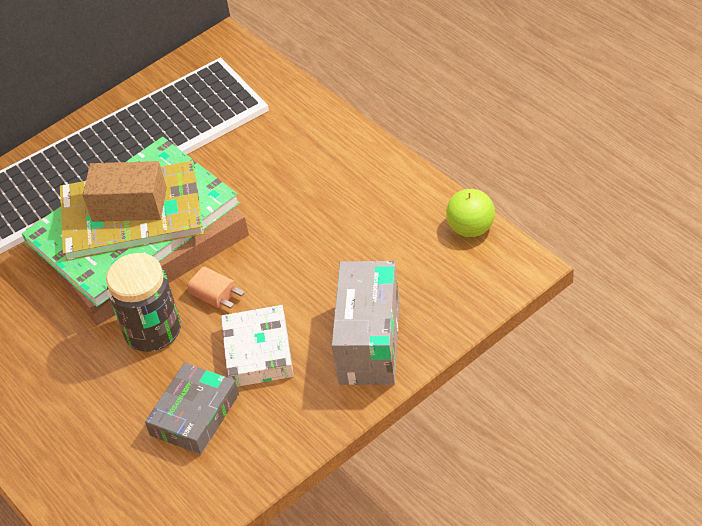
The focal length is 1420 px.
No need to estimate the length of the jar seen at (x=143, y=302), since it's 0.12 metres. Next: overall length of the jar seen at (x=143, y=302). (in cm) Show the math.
True span ≈ 12.0 cm, as given
So the length is 12.0 cm.
